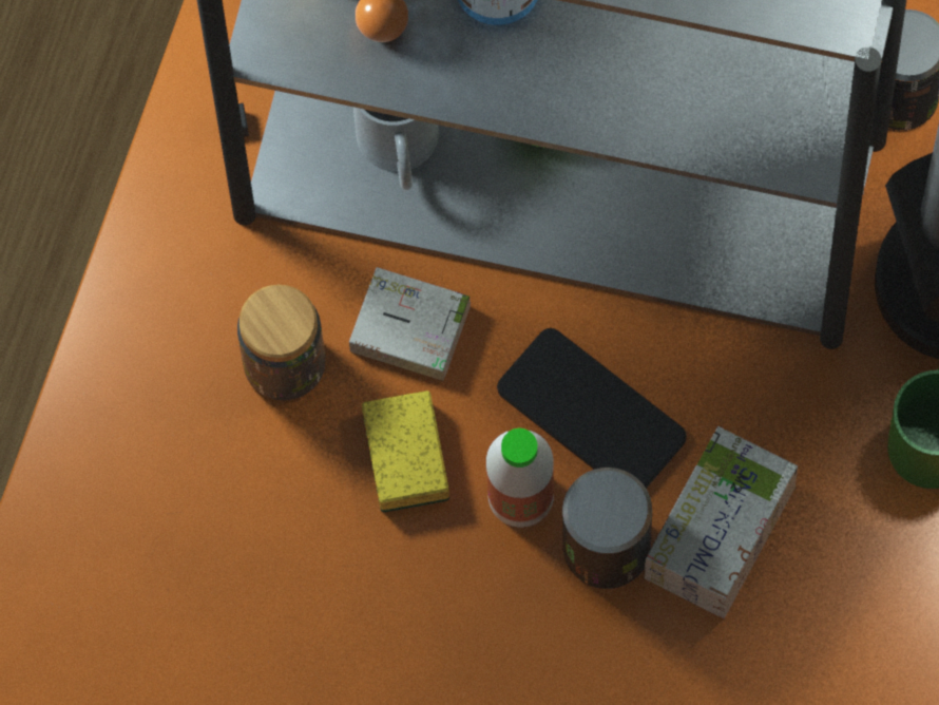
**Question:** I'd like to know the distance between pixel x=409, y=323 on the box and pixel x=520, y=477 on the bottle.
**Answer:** roughly 0.7 ft

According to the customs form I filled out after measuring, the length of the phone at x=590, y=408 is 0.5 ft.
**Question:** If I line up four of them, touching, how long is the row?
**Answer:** 2 ft

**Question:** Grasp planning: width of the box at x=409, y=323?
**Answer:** roughly 0.3 ft

